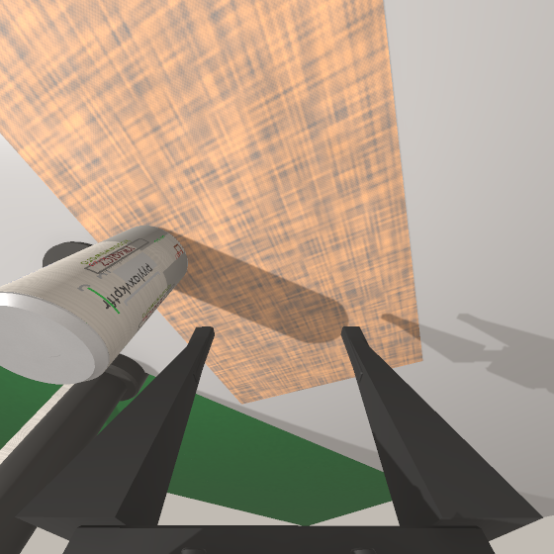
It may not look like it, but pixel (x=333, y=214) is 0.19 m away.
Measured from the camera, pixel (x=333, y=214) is 0.19 m away.
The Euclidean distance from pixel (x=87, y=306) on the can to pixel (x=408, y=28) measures 0.257 m.
